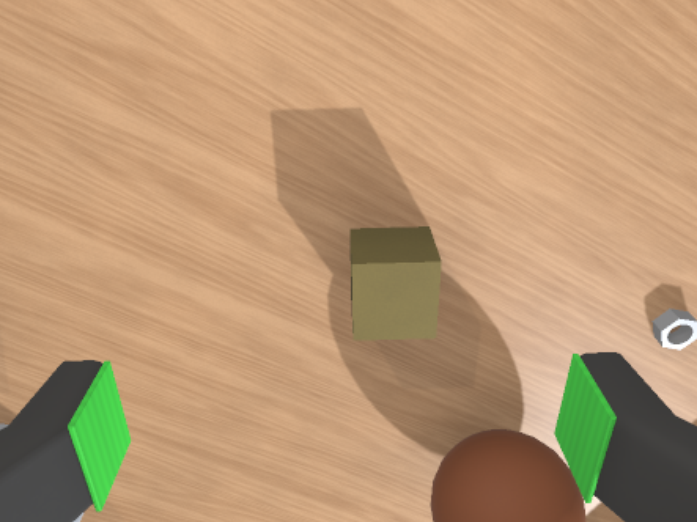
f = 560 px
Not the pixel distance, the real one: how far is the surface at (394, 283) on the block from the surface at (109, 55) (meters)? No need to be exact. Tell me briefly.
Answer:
Roughly 0.11m.
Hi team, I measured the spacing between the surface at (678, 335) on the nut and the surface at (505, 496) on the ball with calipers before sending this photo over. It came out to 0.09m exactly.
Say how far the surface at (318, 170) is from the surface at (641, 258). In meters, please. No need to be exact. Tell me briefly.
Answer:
I get 0.12m.
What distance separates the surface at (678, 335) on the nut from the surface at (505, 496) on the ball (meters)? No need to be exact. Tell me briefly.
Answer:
Straight line: 0.09m.
